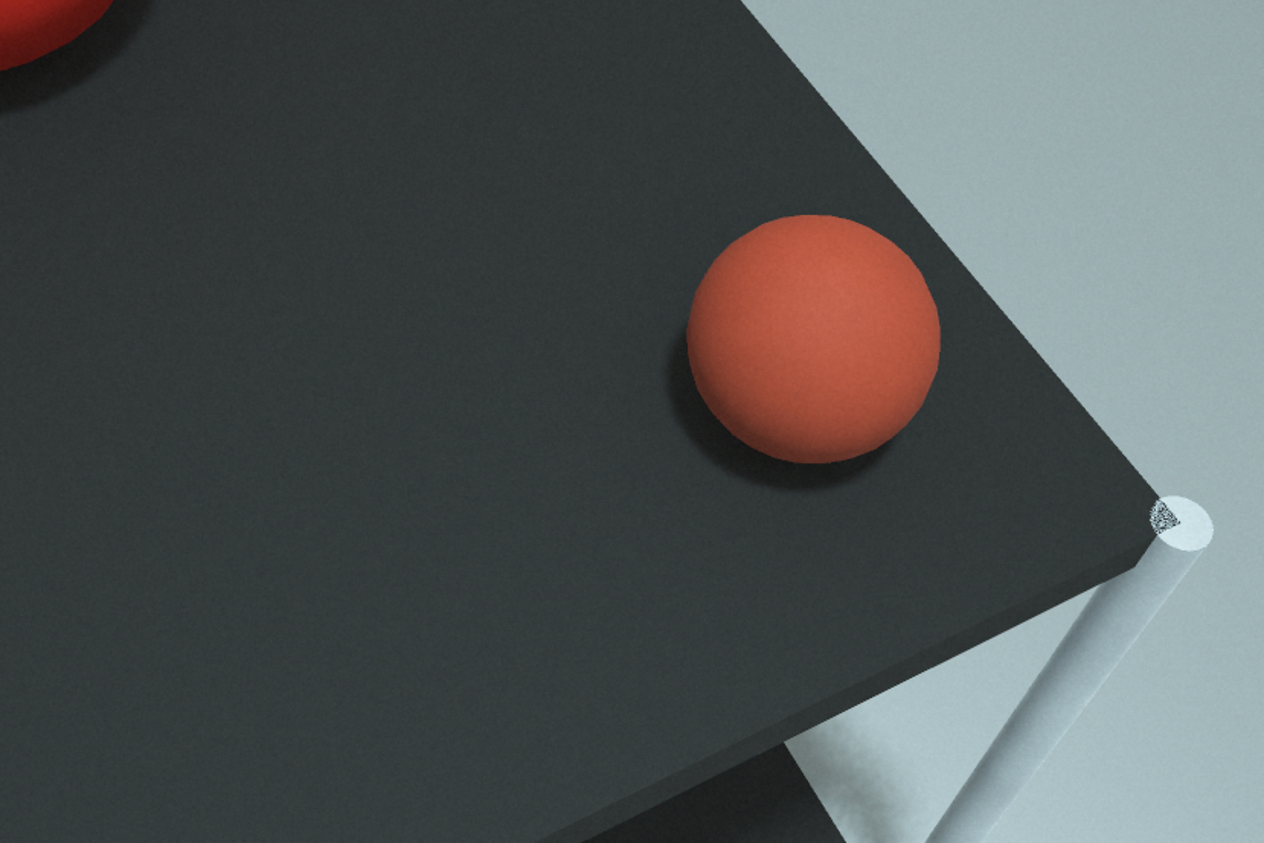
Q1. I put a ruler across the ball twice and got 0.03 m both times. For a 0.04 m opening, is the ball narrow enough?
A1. Yes.

